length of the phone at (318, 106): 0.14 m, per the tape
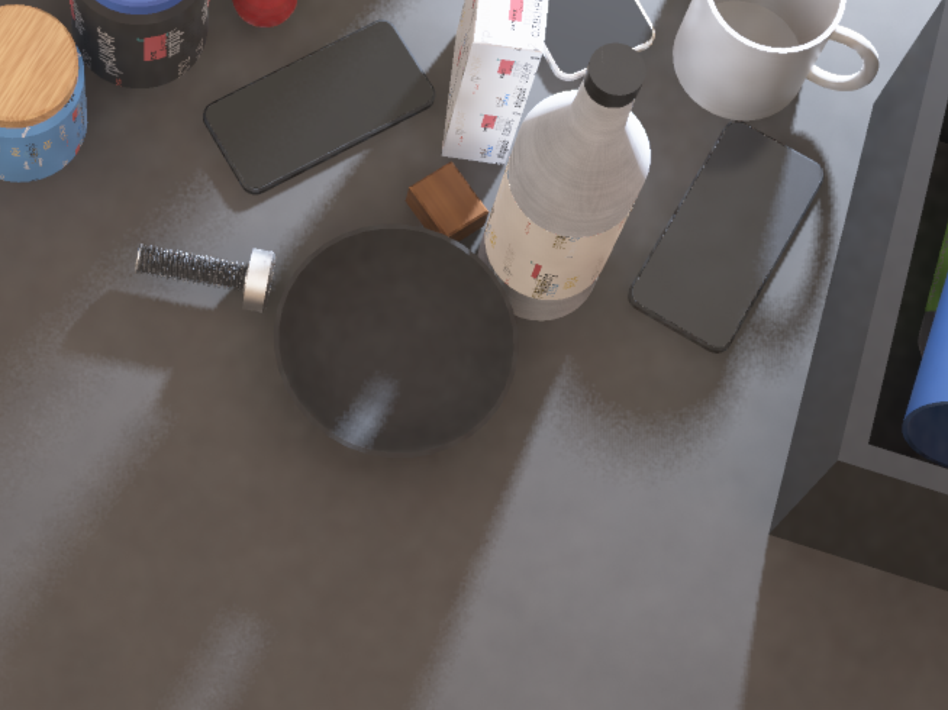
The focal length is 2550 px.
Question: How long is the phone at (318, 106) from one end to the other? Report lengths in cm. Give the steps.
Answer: Actual size = 14.0 cm, as given
So the length is 14.0 cm.
